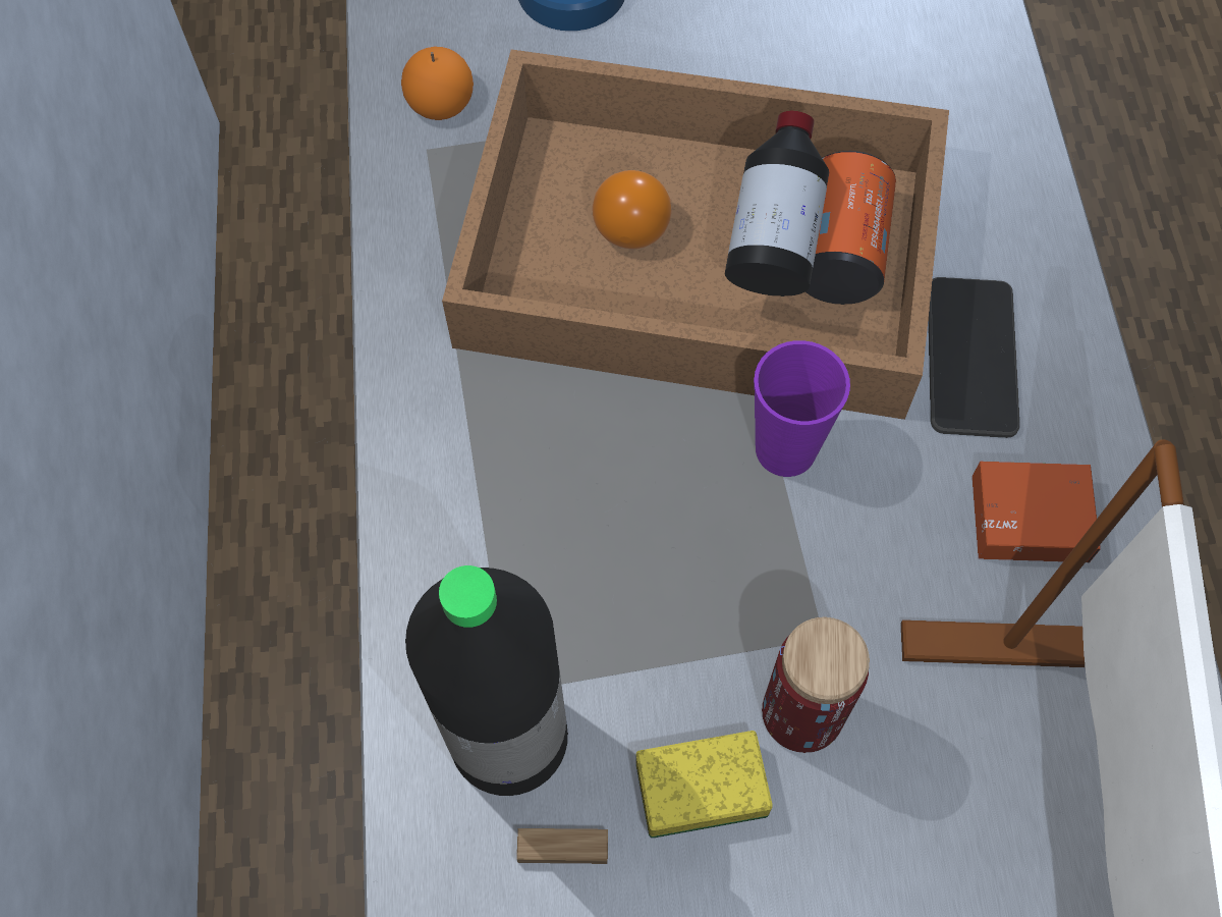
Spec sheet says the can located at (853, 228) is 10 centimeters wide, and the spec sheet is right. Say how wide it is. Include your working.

Physical size: about 10.0 cm (your figure)
No estimate is needed, so the answer is 10.0 cm.
